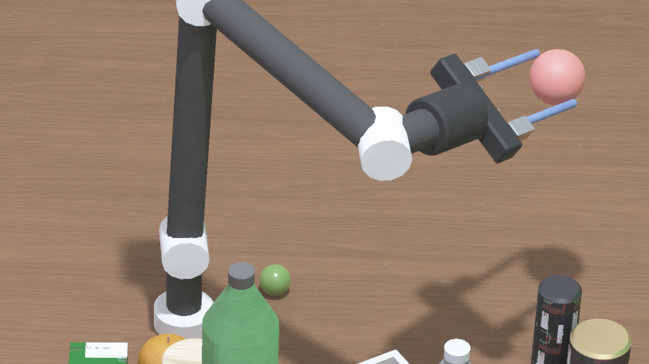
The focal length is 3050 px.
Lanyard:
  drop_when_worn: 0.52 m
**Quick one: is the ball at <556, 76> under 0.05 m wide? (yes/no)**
no

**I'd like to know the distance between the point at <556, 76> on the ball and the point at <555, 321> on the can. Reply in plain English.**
Somewhere around 0.31 m.

